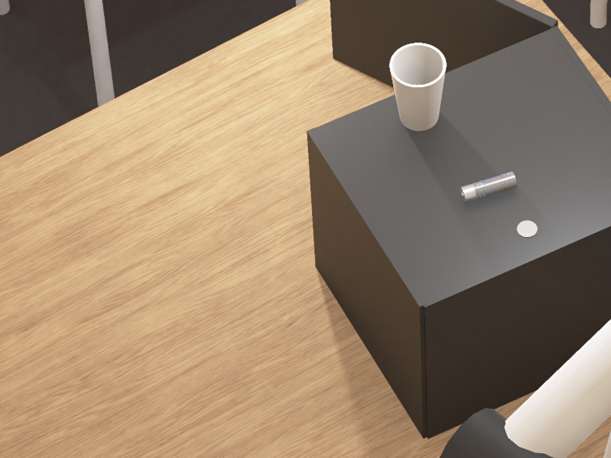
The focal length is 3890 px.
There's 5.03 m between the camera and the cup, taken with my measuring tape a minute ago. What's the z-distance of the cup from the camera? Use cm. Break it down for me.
Depth = 503.0 cm (your figure)
So the depth is 503.0 cm.
